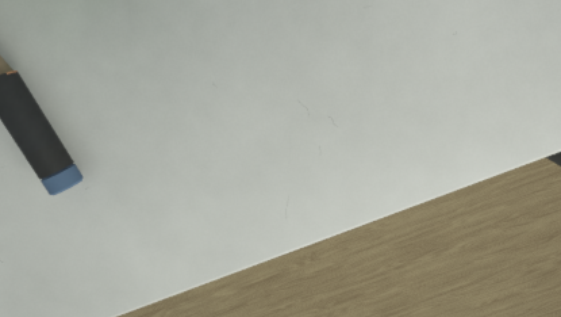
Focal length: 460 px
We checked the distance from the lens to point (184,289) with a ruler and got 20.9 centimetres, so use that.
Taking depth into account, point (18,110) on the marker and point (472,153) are 17.5 centimetres apart.
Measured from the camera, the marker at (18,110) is 17.6 centimetres away.
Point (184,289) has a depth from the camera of 20.9 centimetres.
